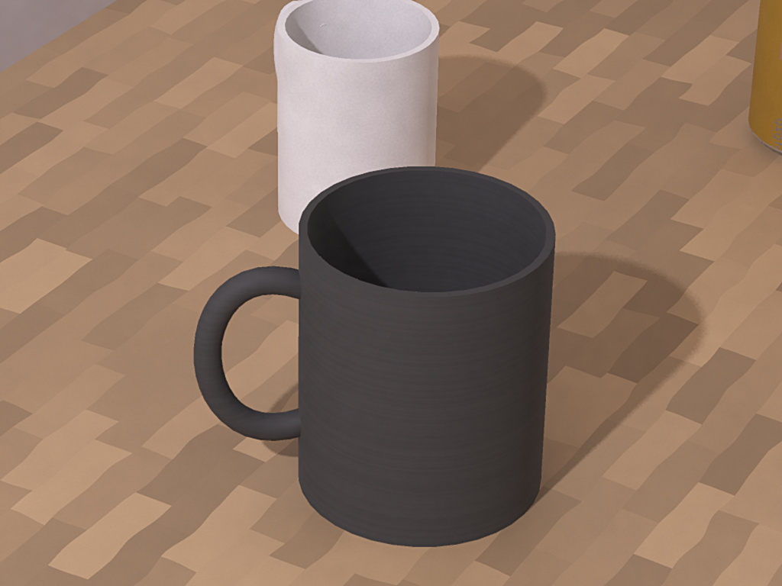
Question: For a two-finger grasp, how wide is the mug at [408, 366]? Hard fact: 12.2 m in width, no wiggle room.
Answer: Roughly 12.2 cm. The 12.2 m figure must have the wrong number or unit.

